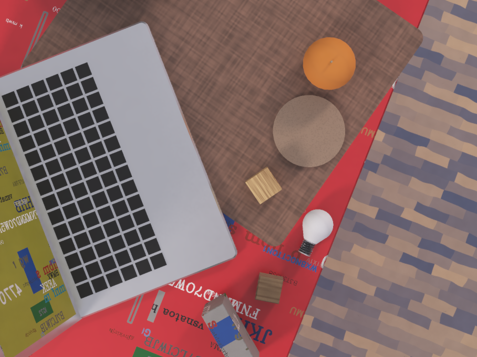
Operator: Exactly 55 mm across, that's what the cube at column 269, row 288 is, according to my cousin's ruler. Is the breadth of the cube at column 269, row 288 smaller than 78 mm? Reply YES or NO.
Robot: YES
